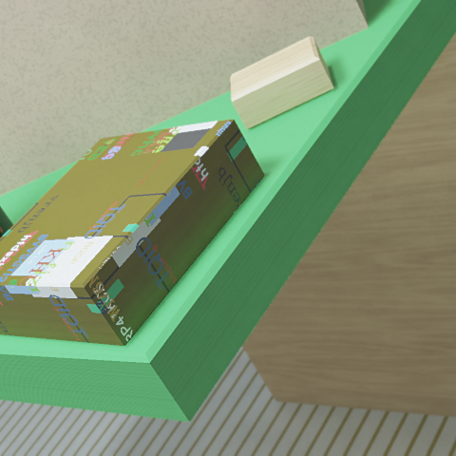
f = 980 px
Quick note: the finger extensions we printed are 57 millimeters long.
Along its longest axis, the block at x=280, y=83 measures 39 millimeters.
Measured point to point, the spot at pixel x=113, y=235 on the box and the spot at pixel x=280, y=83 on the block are 111 millimeters apart.
